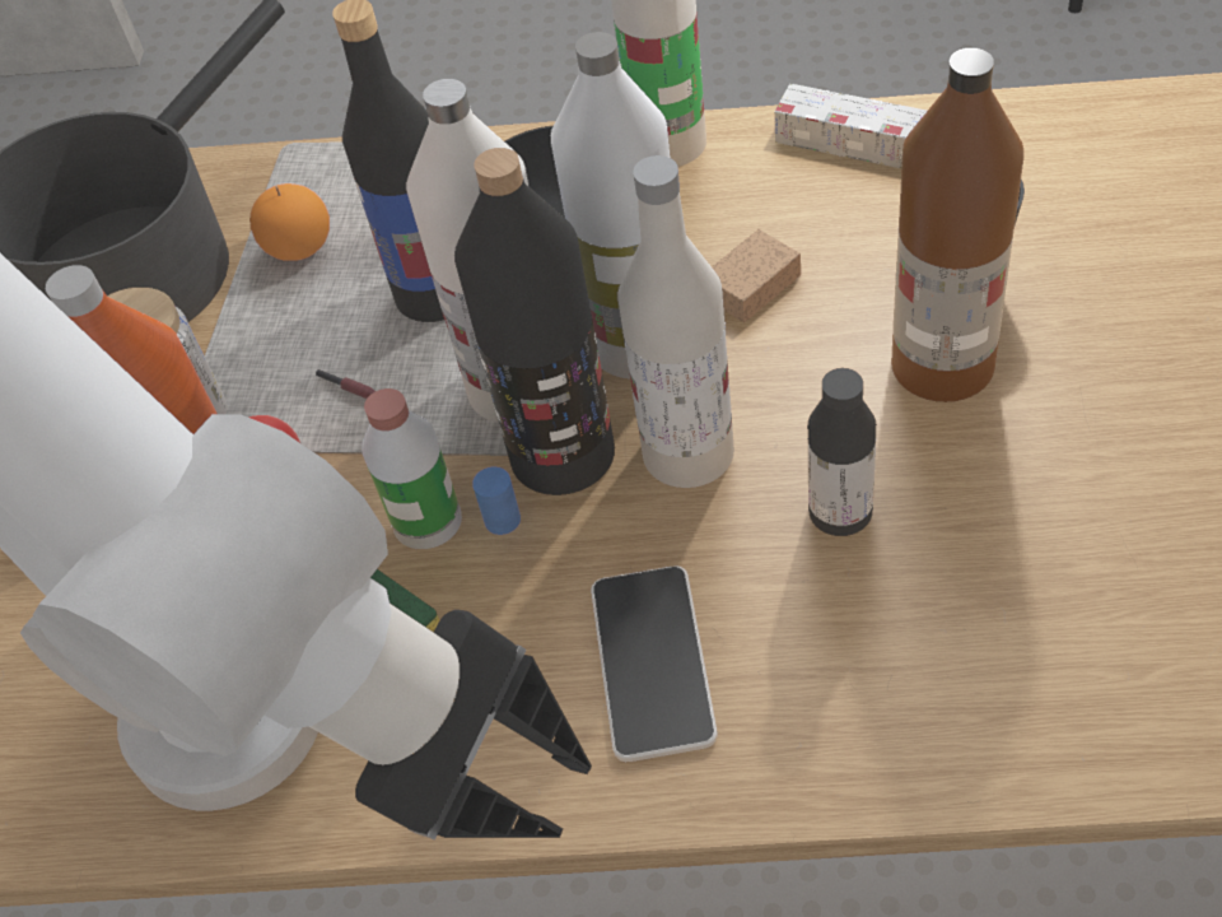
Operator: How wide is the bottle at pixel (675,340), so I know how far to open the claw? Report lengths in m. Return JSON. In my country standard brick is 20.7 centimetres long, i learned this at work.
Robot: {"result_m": 0.074}
